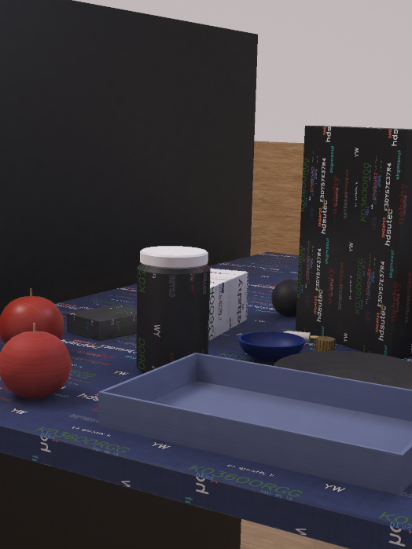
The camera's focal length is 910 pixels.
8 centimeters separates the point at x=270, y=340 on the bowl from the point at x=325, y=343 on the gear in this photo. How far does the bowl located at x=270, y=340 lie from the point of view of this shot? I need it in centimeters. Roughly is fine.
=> 131
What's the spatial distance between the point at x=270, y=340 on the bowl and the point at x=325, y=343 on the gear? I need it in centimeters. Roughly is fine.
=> 8
